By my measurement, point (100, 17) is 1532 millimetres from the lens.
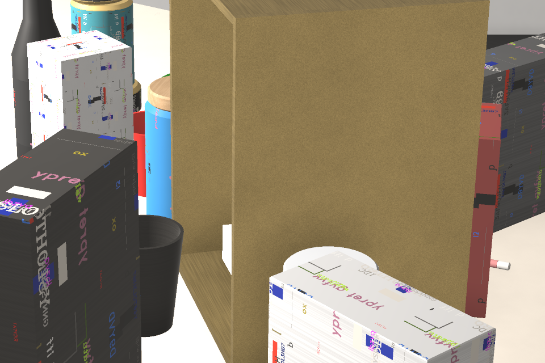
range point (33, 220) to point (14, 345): 91 millimetres
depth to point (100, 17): 1532 millimetres
